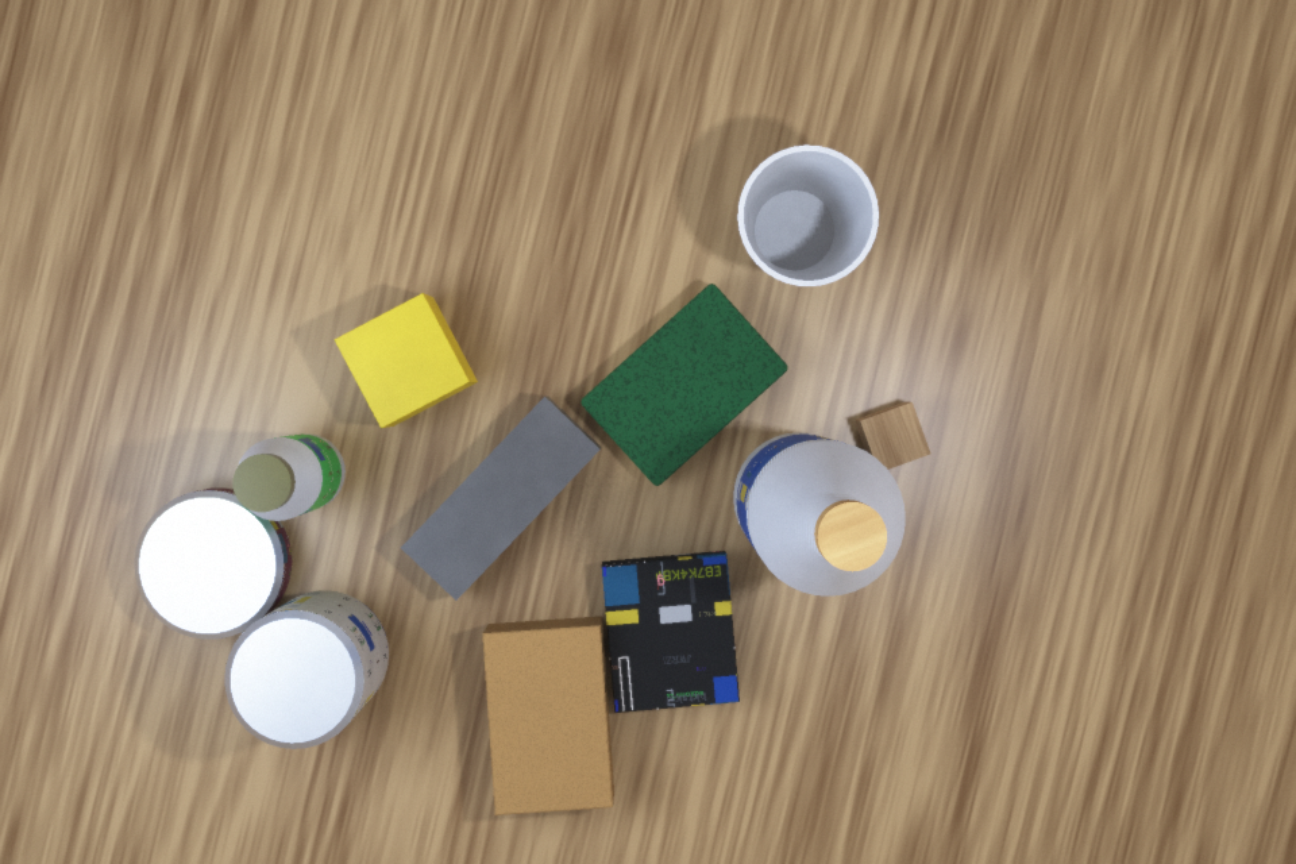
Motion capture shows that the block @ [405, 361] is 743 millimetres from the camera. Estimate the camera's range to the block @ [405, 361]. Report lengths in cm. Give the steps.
Distance ≈ 74.3 cm, as given
There's nothing to calculate: the depth is 74.3 cm.
